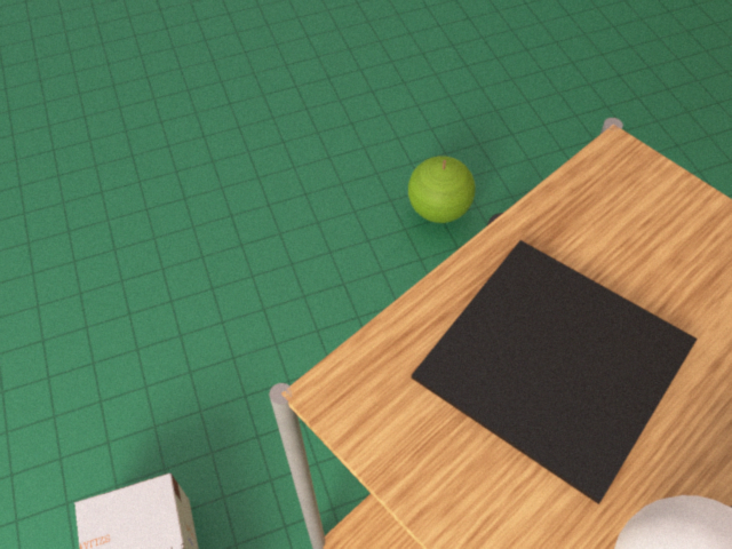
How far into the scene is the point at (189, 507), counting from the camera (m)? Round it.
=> 0.57 metres.
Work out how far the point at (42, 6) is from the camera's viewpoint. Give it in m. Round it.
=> 0.93 metres.
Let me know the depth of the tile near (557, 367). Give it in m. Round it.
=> 0.34 metres.
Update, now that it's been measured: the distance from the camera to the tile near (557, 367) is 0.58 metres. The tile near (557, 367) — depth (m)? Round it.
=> 0.58 metres.
